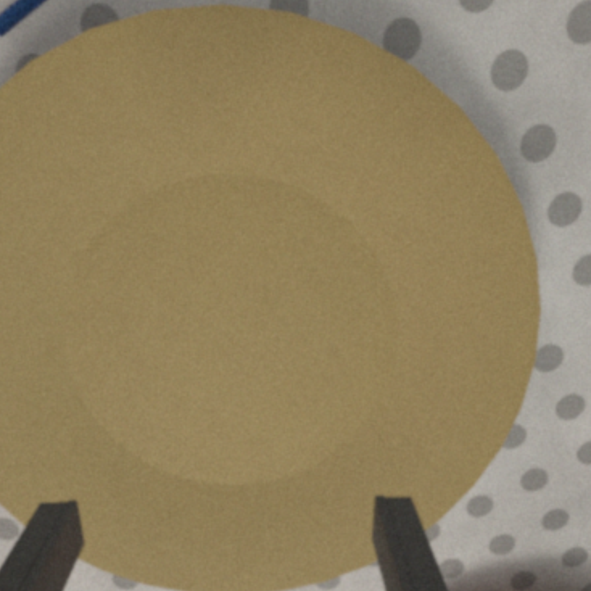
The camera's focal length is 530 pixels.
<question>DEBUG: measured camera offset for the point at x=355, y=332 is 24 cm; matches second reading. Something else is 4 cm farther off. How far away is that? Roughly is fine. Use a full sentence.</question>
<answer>That would be 28 cm.</answer>
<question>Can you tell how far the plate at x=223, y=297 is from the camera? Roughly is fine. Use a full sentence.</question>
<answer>Seen from the camera, the plate at x=223, y=297 lies at a depth of 23 cm.</answer>
